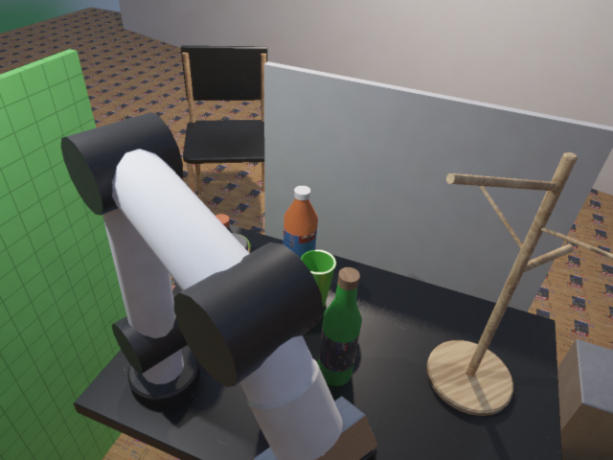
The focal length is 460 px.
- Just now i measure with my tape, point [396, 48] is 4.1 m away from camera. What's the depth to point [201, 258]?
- About 0.465 m.
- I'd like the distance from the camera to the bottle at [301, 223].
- About 1.055 m.
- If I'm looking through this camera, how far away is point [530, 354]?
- About 1.029 m.
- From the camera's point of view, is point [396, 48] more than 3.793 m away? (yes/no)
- Yes.
